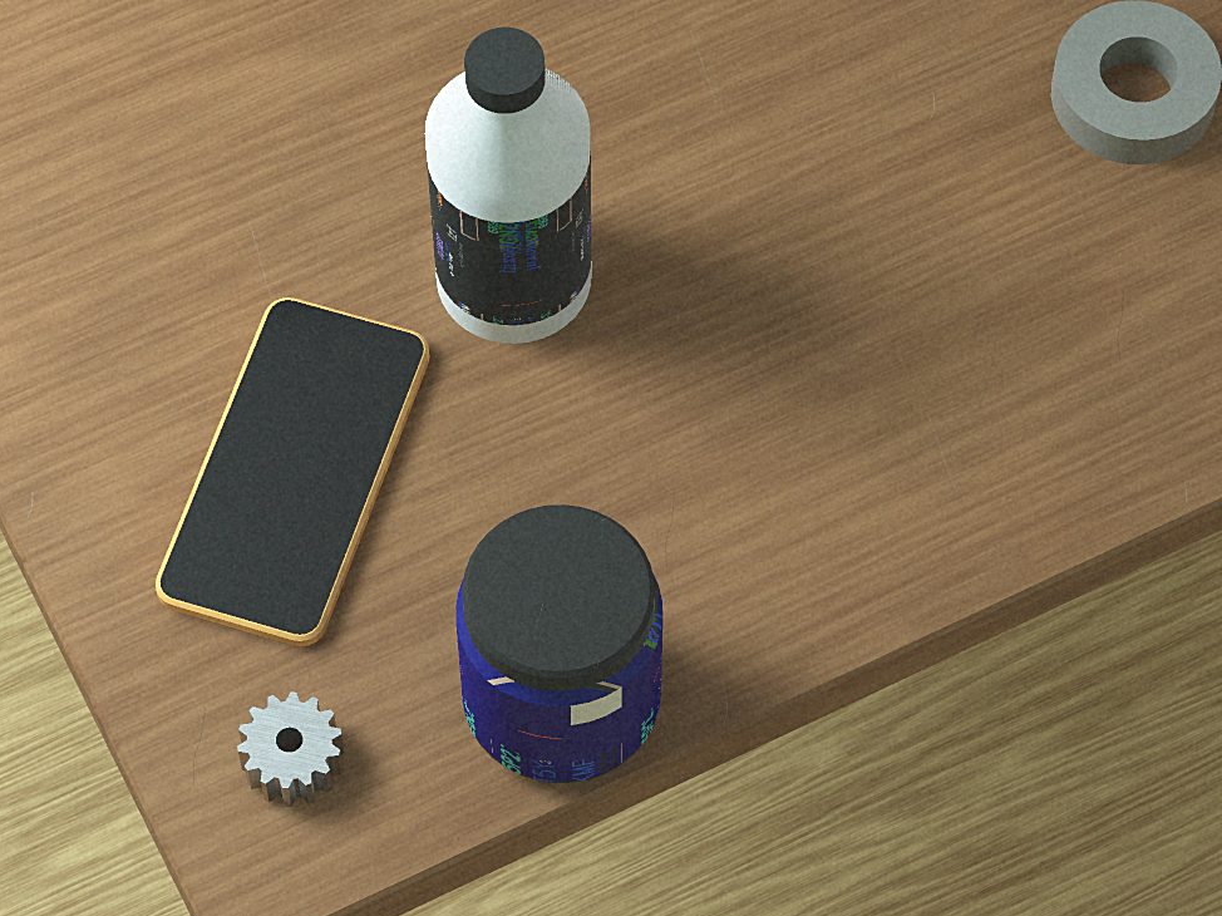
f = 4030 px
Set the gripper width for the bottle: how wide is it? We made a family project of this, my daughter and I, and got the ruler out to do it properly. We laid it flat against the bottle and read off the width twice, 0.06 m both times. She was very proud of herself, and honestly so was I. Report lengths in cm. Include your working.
Real size ≈ 6.0 cm (given)
Answer: 6.0 cm
